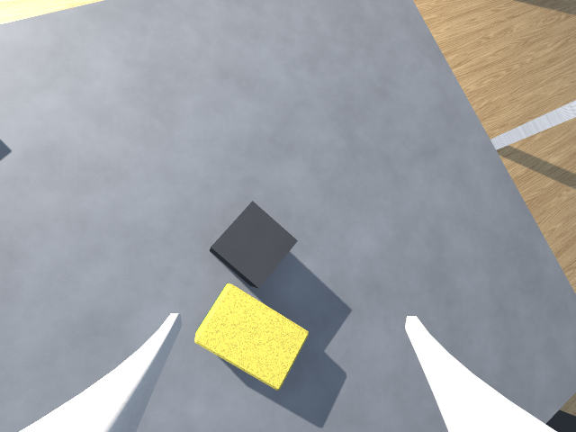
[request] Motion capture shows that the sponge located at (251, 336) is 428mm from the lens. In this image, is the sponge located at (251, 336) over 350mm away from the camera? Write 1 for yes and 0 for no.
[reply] 1
